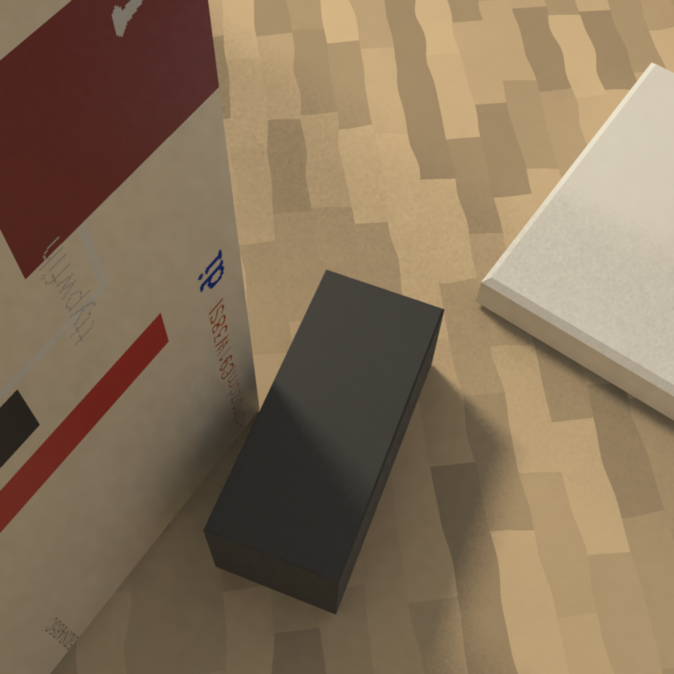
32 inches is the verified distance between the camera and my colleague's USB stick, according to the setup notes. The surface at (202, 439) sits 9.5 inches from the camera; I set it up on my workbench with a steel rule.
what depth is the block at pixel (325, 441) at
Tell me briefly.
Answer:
9.1 inches from the camera.
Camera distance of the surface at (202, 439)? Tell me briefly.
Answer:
It's 9.5 inches, as stated.
